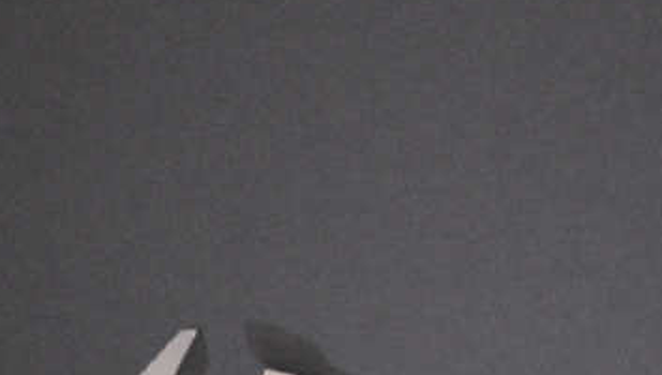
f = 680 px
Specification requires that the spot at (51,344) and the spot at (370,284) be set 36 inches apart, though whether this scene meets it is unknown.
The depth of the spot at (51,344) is 7.6 inches.
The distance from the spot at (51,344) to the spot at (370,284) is 4 inches.
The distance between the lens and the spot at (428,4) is 5.4 inches.
